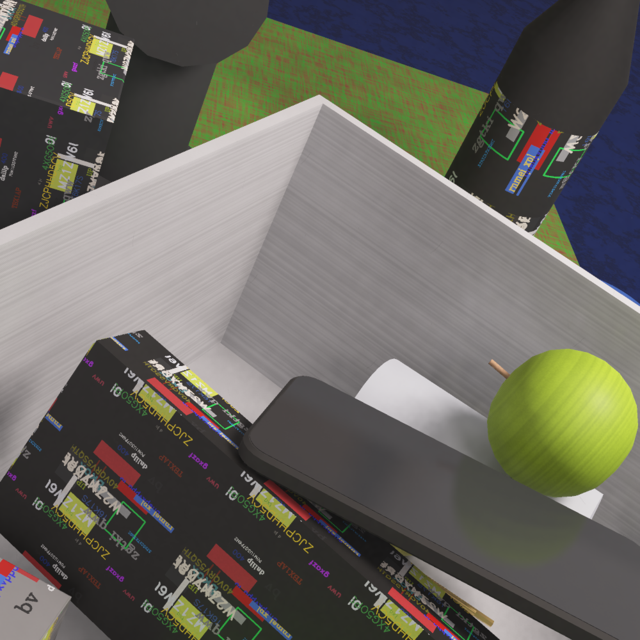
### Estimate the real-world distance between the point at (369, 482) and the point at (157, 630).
Around 9.4 cm.

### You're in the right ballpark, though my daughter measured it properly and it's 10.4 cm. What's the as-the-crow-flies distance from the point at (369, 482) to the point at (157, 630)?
I get 10.4 cm.

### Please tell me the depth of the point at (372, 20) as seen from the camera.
That's 370.6 cm.

